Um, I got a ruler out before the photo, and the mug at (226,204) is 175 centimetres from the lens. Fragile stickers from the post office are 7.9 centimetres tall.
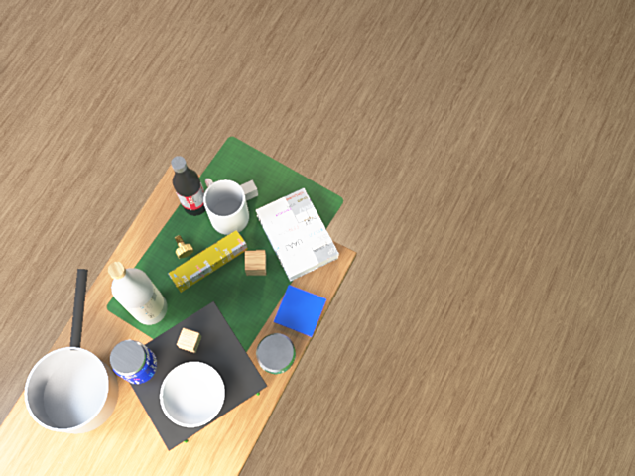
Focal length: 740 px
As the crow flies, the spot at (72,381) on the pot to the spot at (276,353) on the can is 45 centimetres.
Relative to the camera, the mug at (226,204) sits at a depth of 175 centimetres.
